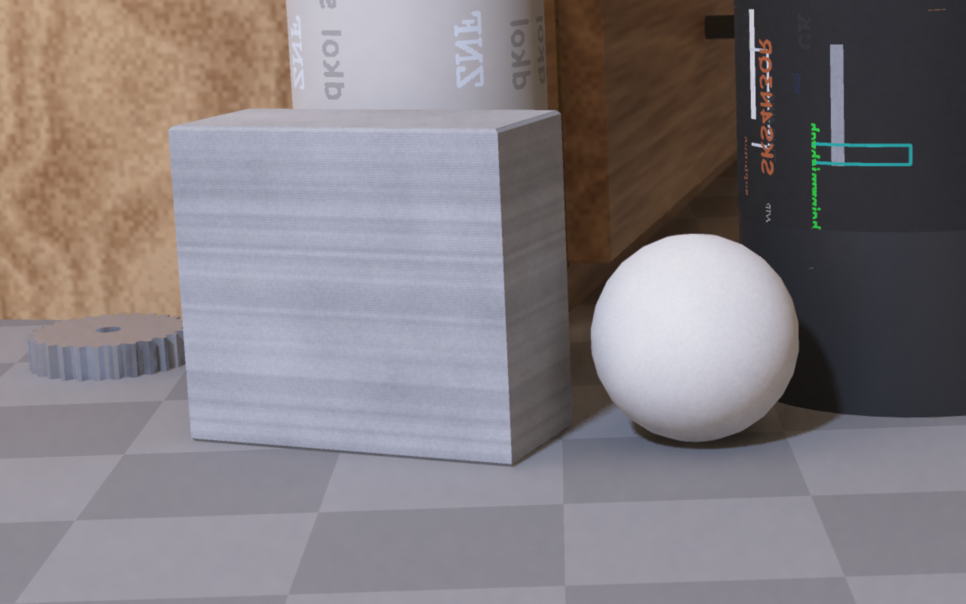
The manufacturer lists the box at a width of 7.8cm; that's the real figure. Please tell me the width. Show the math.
Actual span = 7.8 cm, as given
There's nothing to calculate: the width is 7.8 cm.
